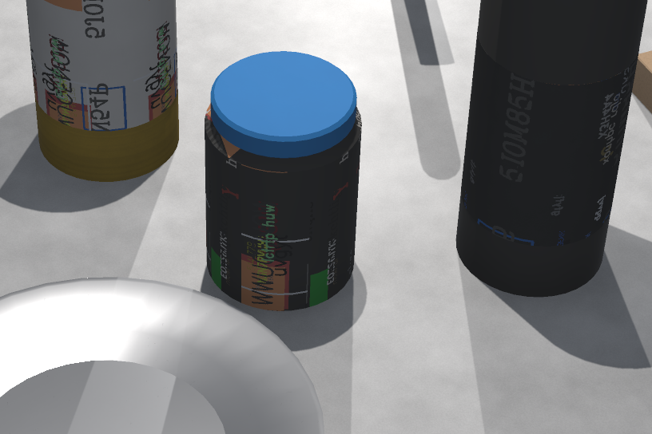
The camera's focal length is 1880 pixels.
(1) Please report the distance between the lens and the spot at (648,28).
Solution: 50.9 inches
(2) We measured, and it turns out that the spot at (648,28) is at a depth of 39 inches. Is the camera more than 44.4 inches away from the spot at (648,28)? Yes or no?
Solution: no
